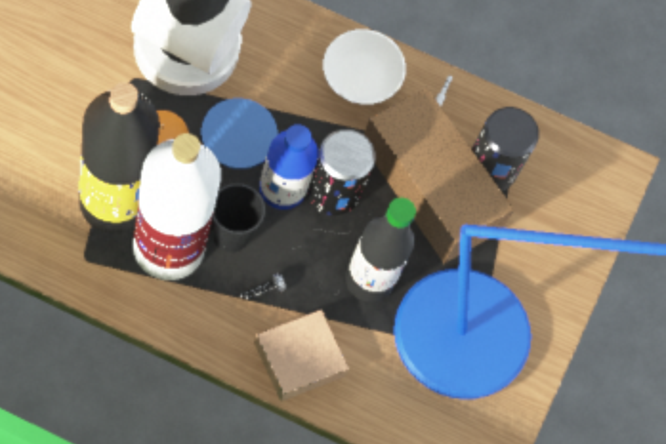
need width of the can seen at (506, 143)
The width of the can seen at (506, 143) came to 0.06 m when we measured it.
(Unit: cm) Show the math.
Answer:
Physical span ~ 6.0 cm (your figure)
No estimate is needed, so the answer is 6.0 cm.
